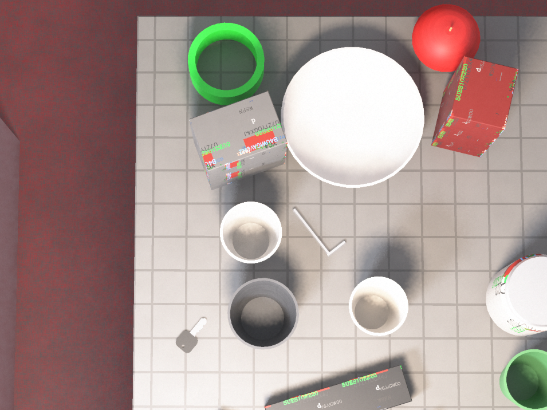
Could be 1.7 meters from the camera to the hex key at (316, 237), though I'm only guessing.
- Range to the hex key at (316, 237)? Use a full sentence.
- The distance between the lens and the hex key at (316, 237) is 1.88 meters.
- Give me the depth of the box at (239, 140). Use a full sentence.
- In camera coordinates, the box at (239, 140) has a depth of 1.74 meters.
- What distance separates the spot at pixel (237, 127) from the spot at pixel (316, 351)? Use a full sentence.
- Taking depth into account, the spot at pixel (237, 127) and the spot at pixel (316, 351) are 0.31 meters apart.
